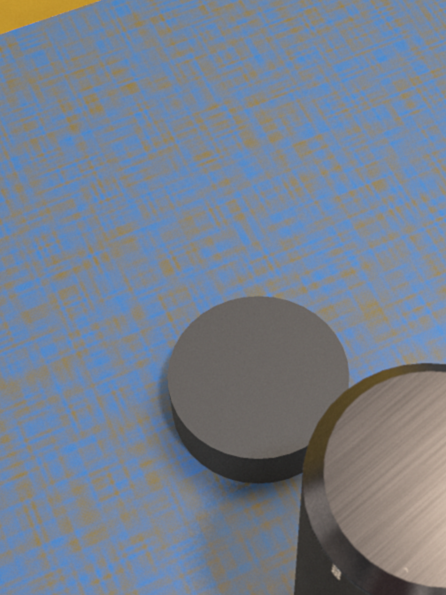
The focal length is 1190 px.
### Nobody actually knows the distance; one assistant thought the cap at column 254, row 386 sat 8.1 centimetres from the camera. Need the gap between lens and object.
36.8 centimetres.

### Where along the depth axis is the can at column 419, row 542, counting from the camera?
22.4 centimetres.

